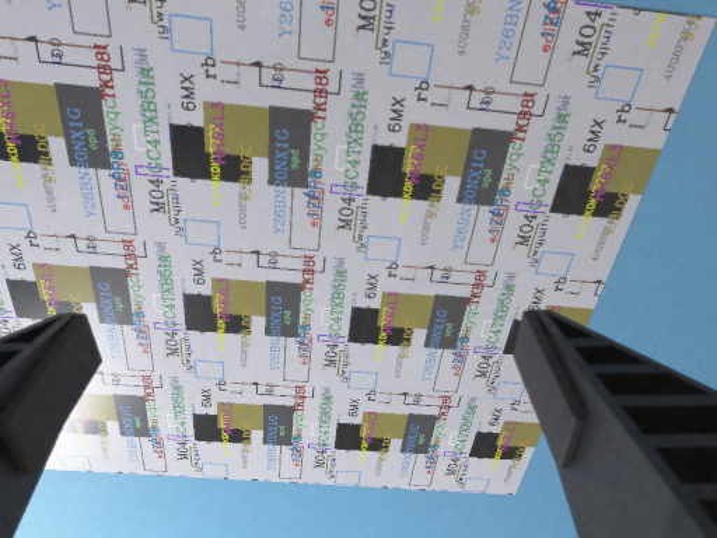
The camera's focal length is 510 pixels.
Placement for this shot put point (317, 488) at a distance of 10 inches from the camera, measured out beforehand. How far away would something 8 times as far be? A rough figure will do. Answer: 80 inches
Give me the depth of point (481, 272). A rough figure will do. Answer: 7 inches
